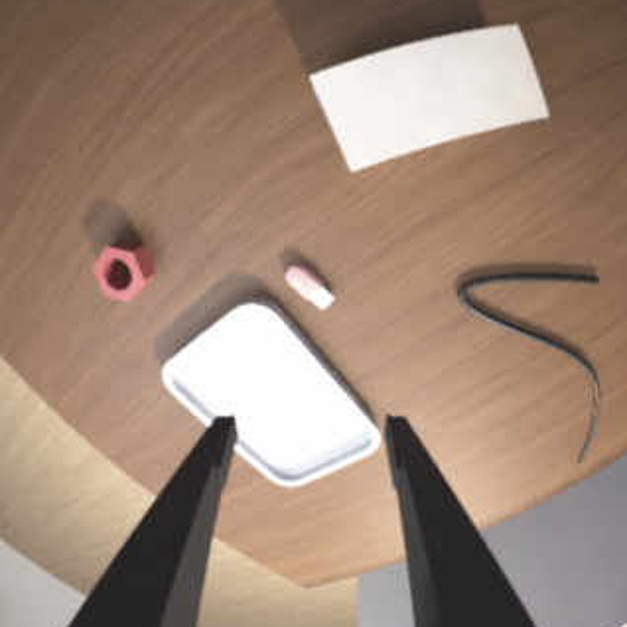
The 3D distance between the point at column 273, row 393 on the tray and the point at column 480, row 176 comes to 8.9 inches.
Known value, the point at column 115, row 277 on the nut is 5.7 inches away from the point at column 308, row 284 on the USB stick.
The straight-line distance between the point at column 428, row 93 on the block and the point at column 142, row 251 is 8.1 inches.
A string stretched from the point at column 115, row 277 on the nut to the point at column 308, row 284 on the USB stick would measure 5.7 inches.
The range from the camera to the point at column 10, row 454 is 65 inches.
